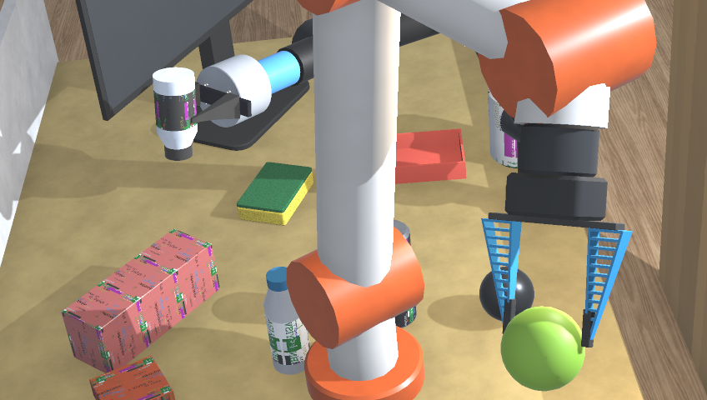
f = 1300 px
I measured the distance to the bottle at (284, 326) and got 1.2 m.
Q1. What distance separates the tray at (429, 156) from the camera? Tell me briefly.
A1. 1.52 m.

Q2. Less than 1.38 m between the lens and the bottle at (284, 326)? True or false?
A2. True

